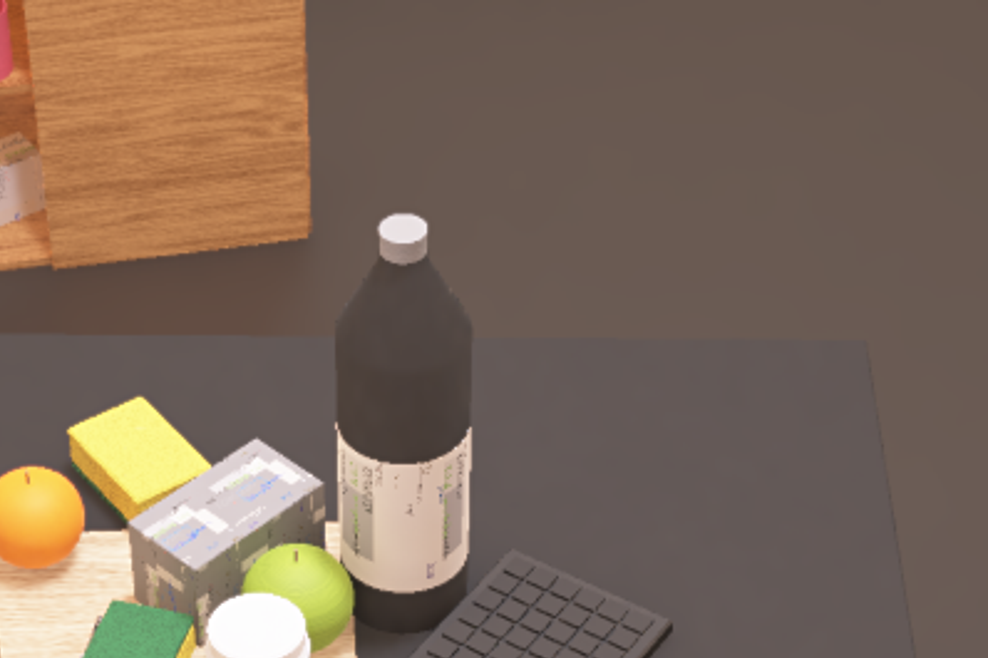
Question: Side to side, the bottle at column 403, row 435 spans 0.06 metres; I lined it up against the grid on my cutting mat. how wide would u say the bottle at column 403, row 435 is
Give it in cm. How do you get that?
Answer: True size ≈ 6.0 cm (as stated)
Answer: 6.0 cm
